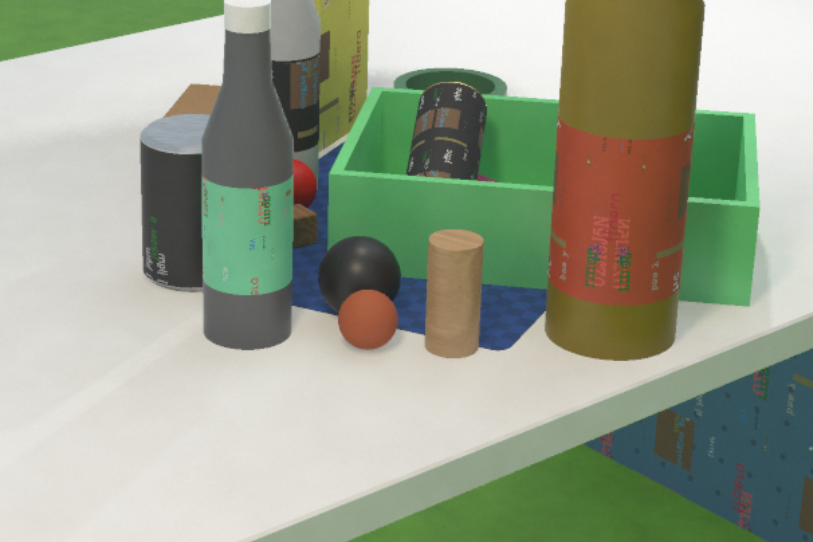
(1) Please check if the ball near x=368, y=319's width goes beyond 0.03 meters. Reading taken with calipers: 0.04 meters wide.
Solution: yes
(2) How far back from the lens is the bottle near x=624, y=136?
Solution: 1.31 meters
